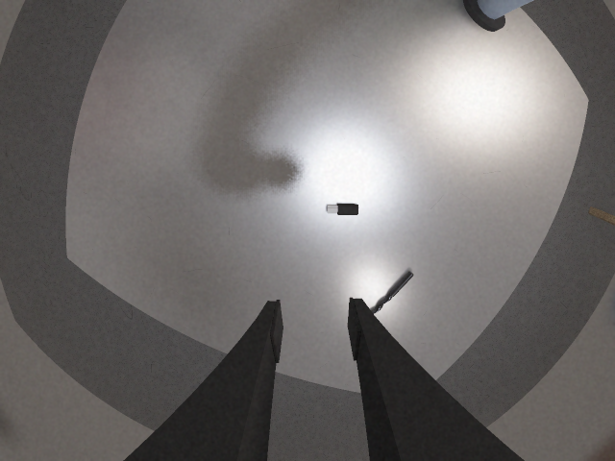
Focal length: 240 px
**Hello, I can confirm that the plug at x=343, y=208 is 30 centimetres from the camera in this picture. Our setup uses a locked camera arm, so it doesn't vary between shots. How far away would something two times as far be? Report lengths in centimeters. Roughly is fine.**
60 centimetres

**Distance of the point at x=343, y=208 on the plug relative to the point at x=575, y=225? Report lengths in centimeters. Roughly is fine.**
217 centimetres

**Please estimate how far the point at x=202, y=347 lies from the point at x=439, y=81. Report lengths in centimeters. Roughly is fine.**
171 centimetres

